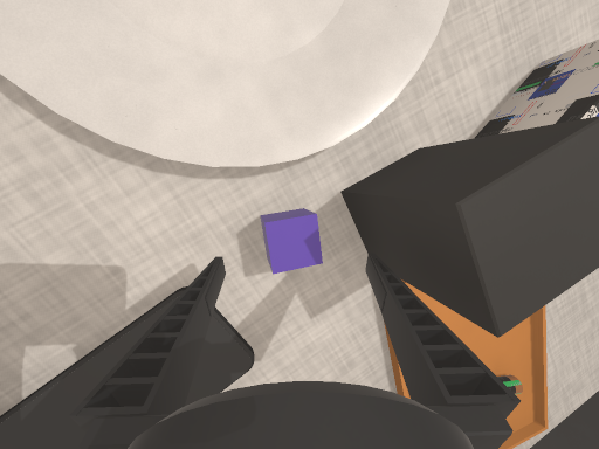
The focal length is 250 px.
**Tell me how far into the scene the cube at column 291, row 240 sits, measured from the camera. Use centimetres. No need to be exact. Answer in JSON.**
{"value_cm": 13}

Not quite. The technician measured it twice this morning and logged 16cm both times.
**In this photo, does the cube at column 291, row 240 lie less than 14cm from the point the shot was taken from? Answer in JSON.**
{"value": false}

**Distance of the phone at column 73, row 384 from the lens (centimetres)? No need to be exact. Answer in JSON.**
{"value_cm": 17}

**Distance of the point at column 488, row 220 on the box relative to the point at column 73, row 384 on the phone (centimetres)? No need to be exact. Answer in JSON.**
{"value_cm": 26}

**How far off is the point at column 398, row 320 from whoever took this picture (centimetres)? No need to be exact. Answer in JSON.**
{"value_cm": 11}

